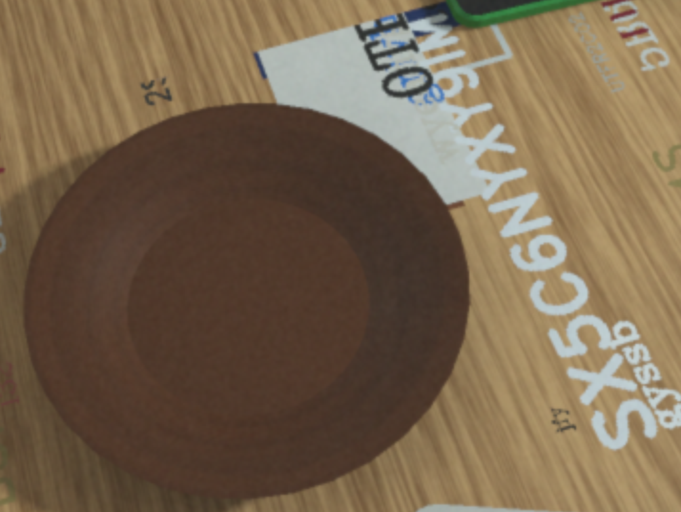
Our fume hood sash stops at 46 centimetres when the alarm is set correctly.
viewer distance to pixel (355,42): 47.9 centimetres
